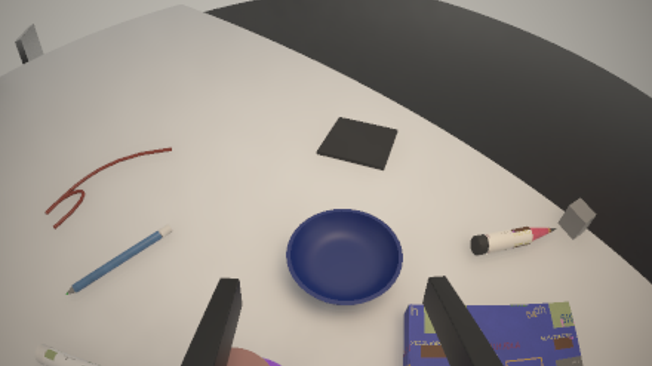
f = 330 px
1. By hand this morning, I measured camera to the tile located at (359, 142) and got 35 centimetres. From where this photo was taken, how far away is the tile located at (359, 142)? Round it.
35 centimetres from the camera.
